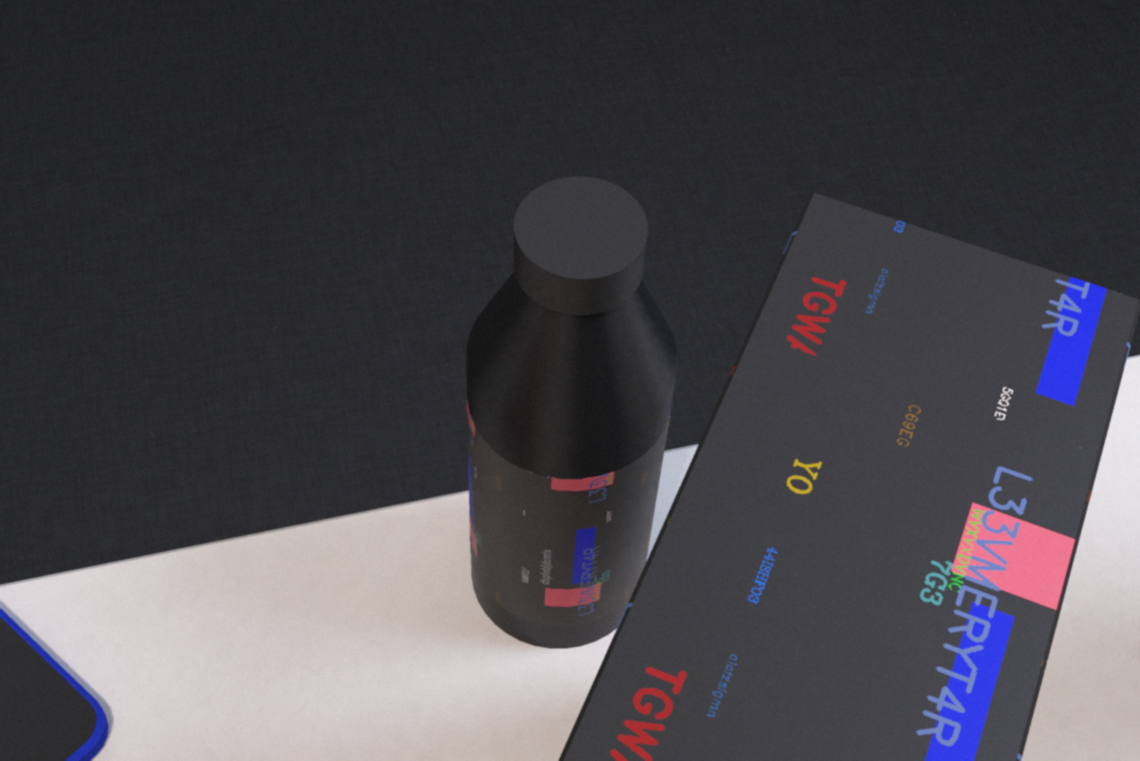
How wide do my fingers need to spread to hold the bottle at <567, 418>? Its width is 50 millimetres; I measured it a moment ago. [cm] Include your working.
Real span = 5.0 cm (from the question)
There's nothing to calculate: the width is 5.0 cm.
